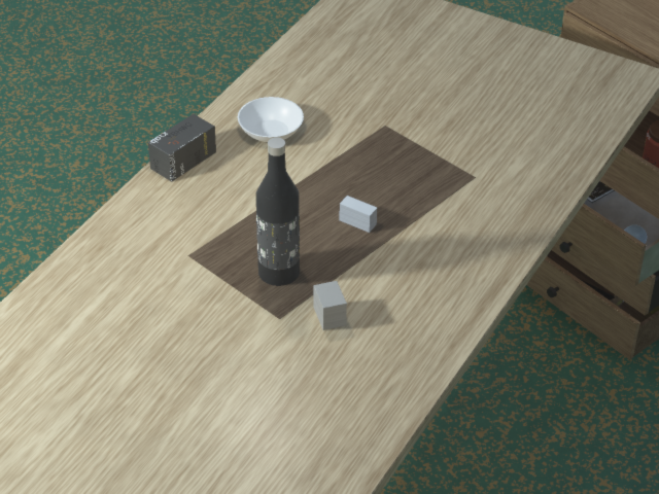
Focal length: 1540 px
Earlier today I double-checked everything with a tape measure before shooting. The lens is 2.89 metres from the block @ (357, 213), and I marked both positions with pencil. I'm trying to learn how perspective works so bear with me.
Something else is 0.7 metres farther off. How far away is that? Going by the figure you gave, it's 3.59 metres.
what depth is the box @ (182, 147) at In camera coordinates, the box @ (182, 147) has a depth of 2.99 metres.
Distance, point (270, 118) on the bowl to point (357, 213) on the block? A string stretched from point (270, 118) on the bowl to point (357, 213) on the block would measure 0.38 metres.
